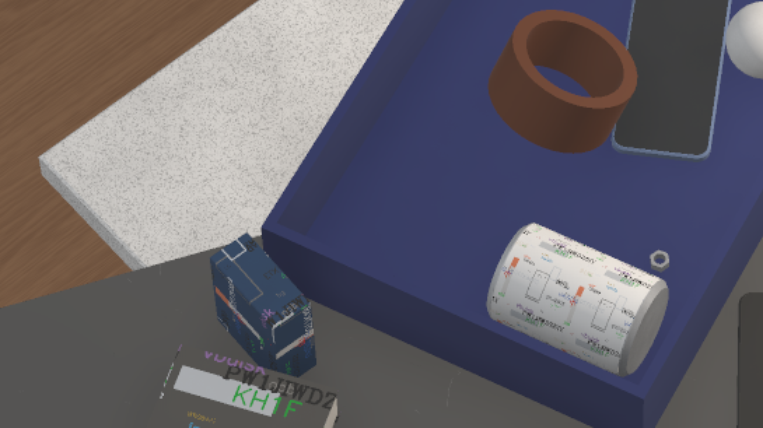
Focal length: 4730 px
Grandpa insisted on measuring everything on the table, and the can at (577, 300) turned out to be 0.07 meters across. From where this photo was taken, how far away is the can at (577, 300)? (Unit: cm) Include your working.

True size = 7.0 cm (as stated)
Endpoints: (555, 348), (598, 252)
Apparent size = sqrt((598 - 555)^2 + (348 - 252)^2) = 105 px
Distance = focal length * true size / apparent size = 4730 * 7.0 / 105 = 315.3 cm
